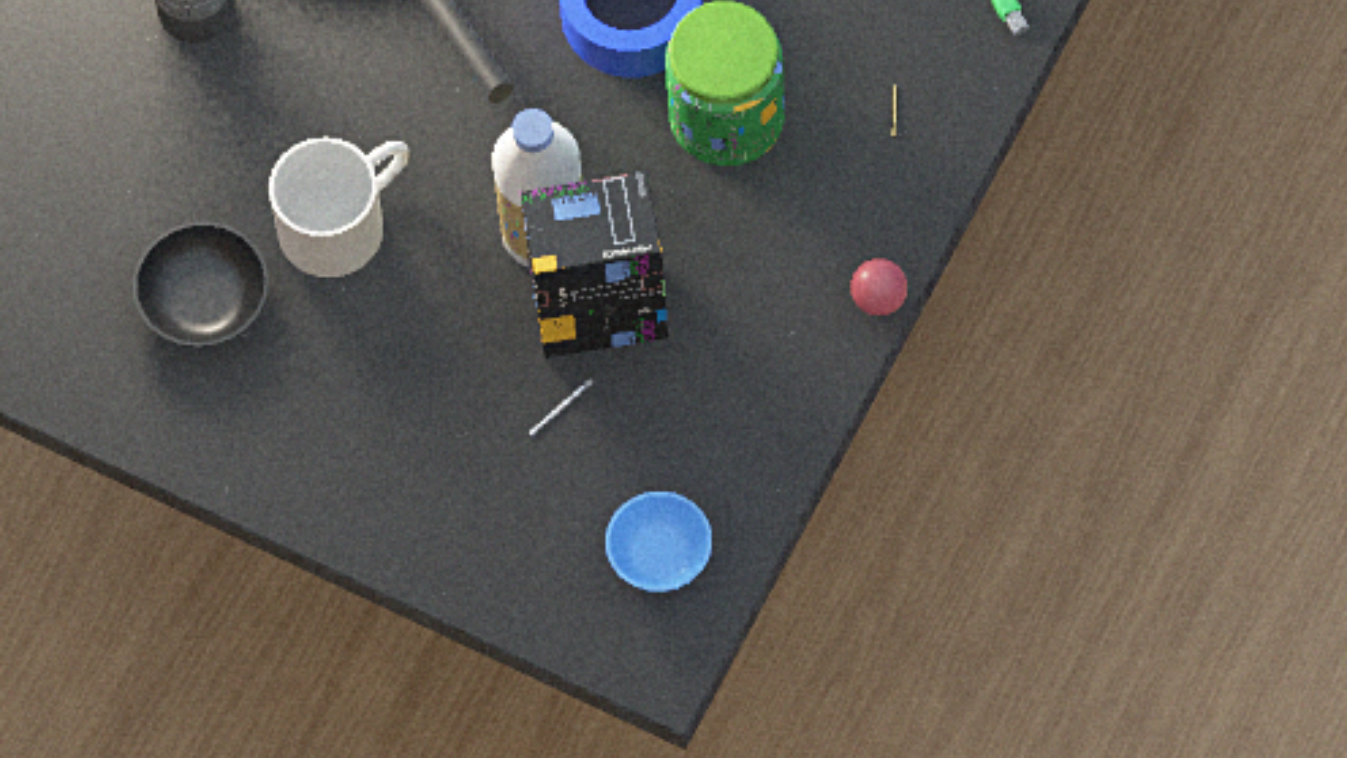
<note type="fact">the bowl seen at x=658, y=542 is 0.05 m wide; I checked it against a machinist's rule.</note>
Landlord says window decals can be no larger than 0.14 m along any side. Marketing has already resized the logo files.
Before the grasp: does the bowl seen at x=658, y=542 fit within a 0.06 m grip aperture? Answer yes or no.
Yes.
